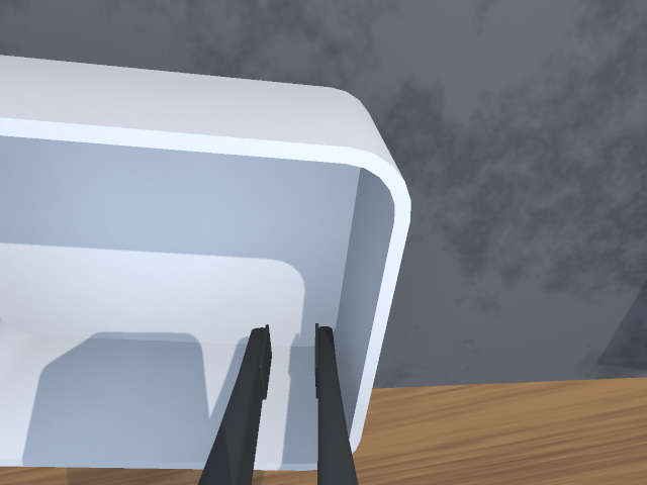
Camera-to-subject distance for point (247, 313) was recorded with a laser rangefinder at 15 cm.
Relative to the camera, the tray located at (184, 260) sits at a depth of 13.8 cm.
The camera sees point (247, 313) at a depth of 15 cm.
